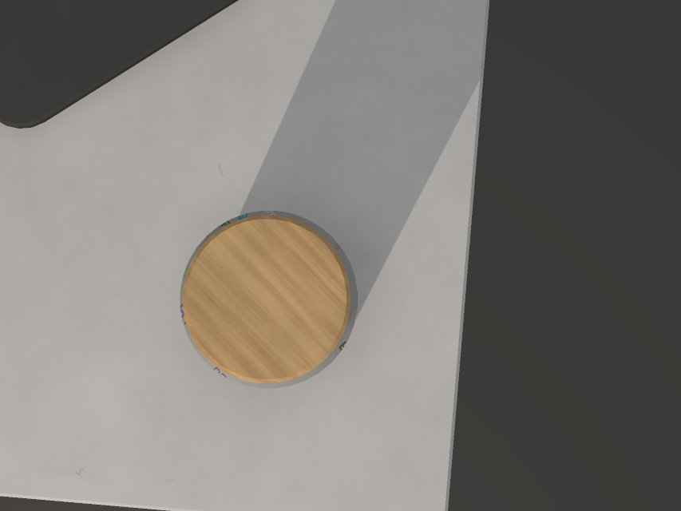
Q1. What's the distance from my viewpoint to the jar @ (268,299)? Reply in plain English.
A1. The depth is 640 mm.

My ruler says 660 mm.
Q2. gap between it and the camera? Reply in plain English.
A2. The answer is 660 mm.

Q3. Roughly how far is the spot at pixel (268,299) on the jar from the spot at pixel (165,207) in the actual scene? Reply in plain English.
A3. Straight line: 184 mm.

